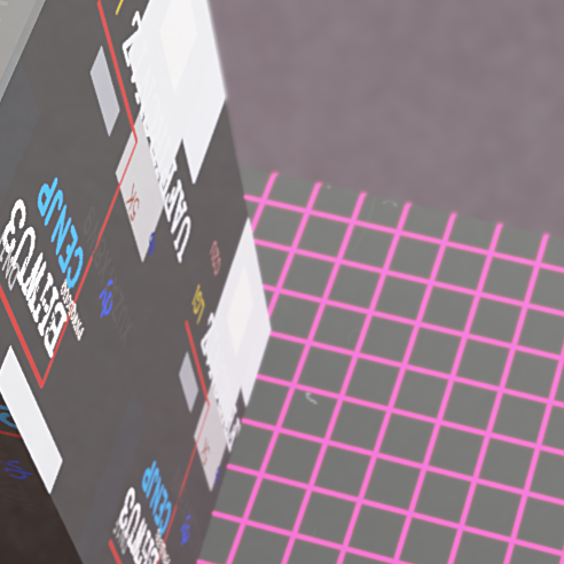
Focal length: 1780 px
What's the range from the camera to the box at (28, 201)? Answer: The depth is 10 inches.
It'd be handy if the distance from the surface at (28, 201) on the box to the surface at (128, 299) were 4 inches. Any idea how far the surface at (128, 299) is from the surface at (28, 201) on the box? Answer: Roughly 2 inches in a straight line.
